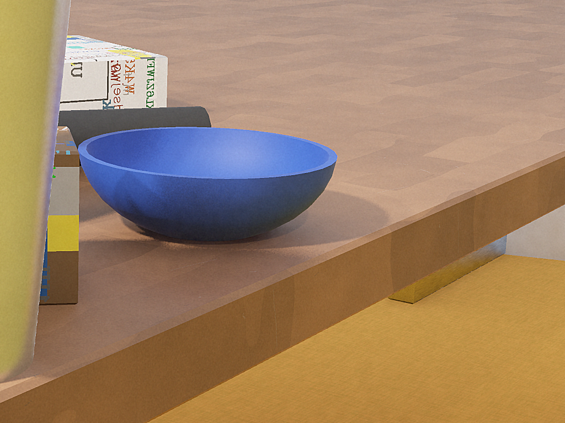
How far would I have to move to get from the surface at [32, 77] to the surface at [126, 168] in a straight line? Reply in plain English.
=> Between the surface at [32, 77] and the surface at [126, 168], the distance is 0.143 m.
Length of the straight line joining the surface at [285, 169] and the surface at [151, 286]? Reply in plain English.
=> The segment joining the surface at [285, 169] and the surface at [151, 286] has a length of 0.118 m.
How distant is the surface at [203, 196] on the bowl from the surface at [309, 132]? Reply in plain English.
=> The straight-line distance between the surface at [203, 196] on the bowl and the surface at [309, 132] is 0.259 m.
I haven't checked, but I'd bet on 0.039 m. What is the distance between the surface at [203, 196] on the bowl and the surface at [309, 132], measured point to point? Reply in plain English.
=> As the crow flies, the surface at [203, 196] on the bowl to the surface at [309, 132] is 0.259 m.
